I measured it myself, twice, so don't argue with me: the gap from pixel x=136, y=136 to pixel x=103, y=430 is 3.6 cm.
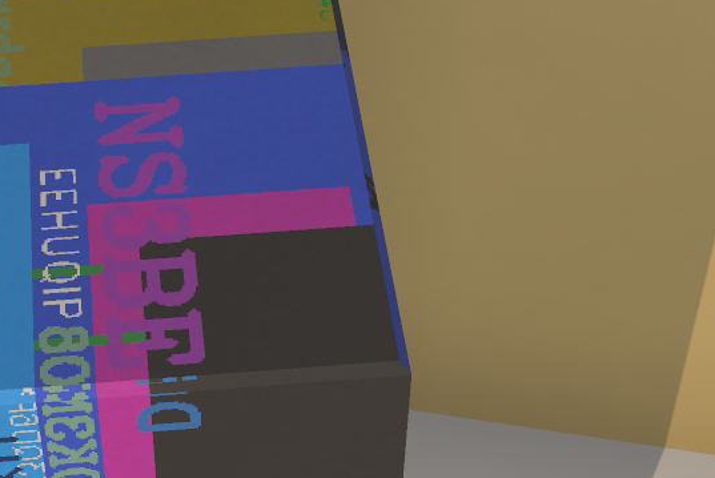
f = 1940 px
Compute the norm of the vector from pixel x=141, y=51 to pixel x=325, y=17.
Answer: Around 2.1 cm.
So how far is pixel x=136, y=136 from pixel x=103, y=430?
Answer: 3.6 cm.
